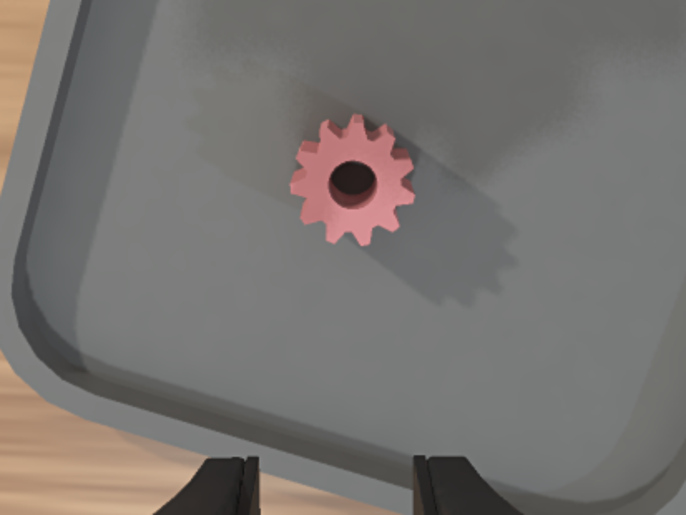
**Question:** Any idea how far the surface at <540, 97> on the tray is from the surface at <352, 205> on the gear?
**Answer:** 4.9 cm

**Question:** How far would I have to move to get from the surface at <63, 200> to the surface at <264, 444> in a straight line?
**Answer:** 7.3 cm

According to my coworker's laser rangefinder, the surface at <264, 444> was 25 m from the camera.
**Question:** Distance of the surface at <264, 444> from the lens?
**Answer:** Roughly 24.7 cm. The 25 m figure must have the wrong number or unit.

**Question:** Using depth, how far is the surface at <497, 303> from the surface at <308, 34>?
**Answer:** 7.6 cm

